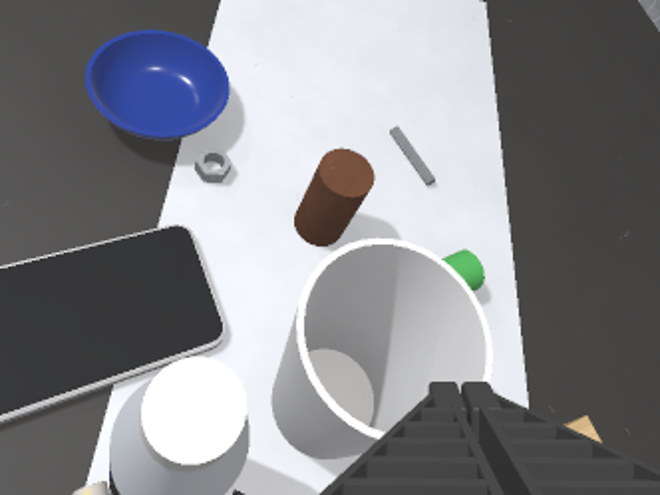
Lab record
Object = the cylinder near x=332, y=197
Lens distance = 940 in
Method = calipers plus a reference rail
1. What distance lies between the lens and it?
Roughly 13.5 in. The 940 in figure must have the wrong number or unit.
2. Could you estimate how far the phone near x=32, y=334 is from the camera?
Approximately 12.4 in.
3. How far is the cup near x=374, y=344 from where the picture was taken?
About 13.4 in.
